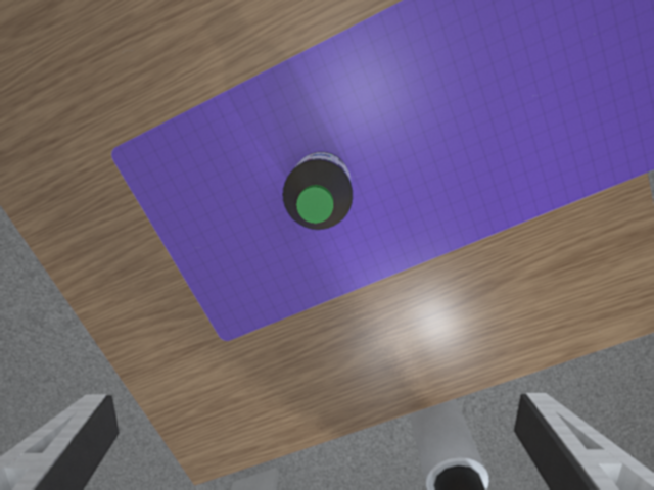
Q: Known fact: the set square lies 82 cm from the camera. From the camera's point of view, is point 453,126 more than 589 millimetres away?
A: no
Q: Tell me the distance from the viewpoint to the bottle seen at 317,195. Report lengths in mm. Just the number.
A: 324
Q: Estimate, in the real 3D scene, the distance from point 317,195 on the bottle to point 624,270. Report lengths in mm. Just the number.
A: 417
